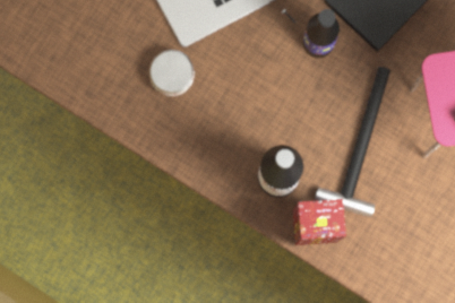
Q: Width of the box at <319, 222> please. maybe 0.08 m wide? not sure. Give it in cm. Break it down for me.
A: Depth: about 246.4 cm
Opposite edges: (294, 224), (344, 220)
Size in pixels = sqrt((344 - 294)^2 + (224 - 220)^2) = 50 px
Focal length: about 1410 px
Physical size = depth * size in pixels / focal length = 246.4 * 50 / 1410 = 8.7 cm
